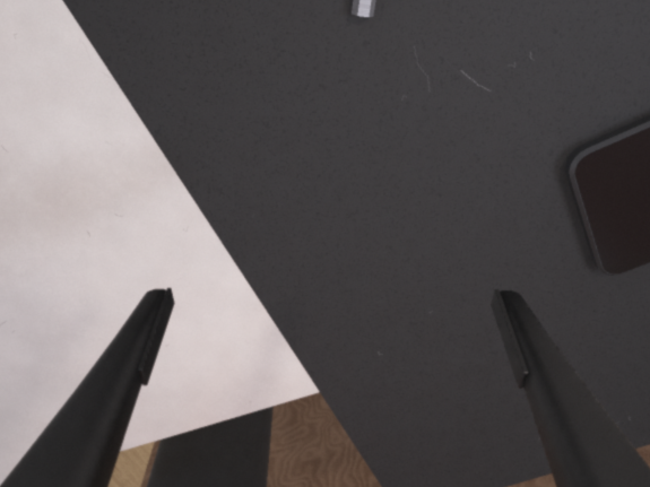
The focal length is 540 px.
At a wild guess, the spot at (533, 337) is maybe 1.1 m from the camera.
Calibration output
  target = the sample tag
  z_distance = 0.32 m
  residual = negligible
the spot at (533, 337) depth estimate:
0.12 m
